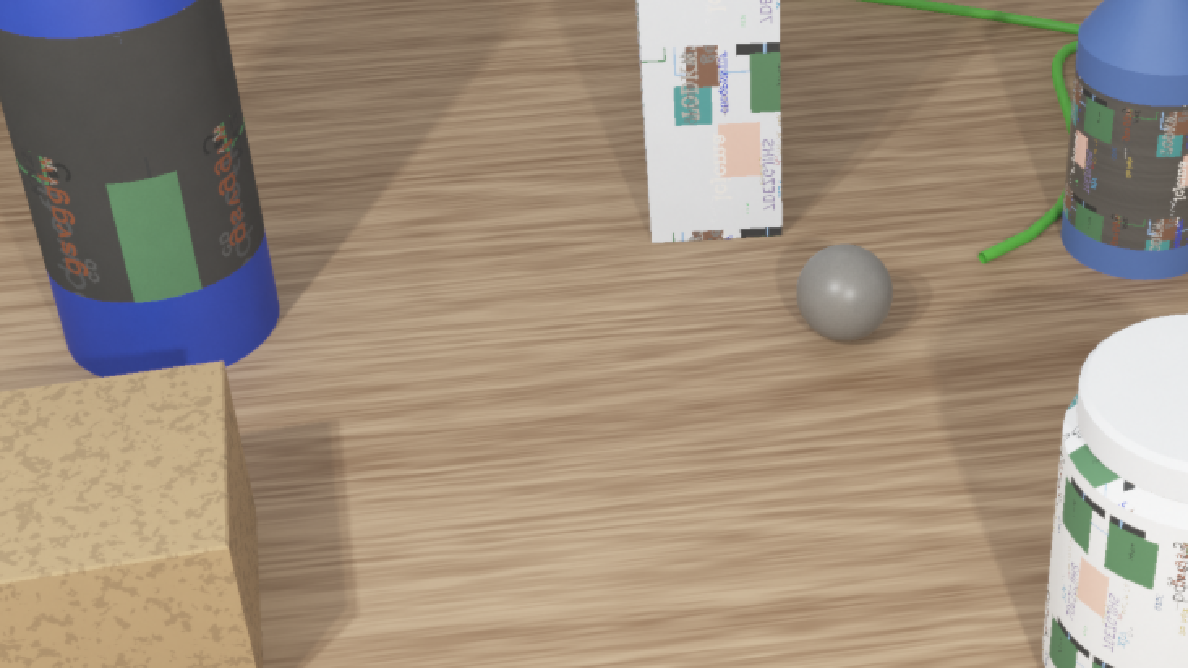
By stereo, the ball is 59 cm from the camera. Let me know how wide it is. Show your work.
Distance = 59.0 cm (from the question)
Opposite edges: (796, 293), (892, 293)
Size in pixels = 892 - 796 = 96 px
Focal length ≈ 2020 px
Physical size = distance × size in pixels / focal length = 59.0 × 96 / 2020 = 2.8 cm
